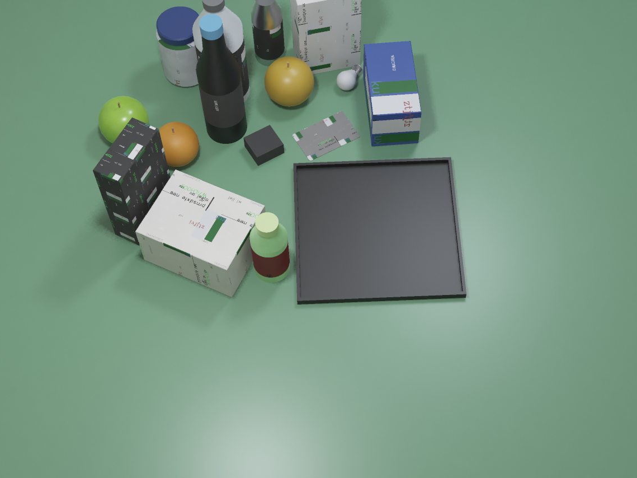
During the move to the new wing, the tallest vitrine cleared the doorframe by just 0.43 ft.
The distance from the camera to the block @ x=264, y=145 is 5 ft.
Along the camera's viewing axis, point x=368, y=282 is 5 ft out.
